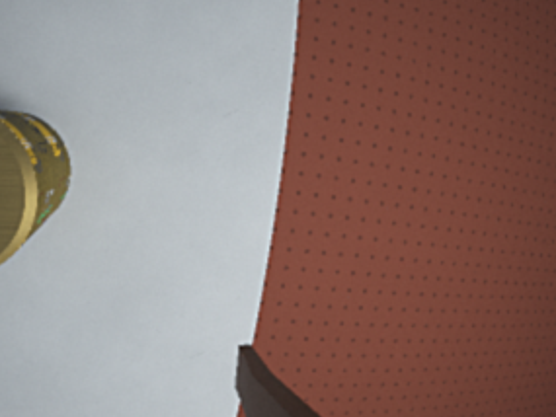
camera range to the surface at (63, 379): 29.8 cm.
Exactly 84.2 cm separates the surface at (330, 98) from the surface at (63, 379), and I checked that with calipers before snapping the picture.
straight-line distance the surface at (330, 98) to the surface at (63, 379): 84.2 cm.
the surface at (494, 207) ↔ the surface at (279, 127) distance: 104.5 cm.
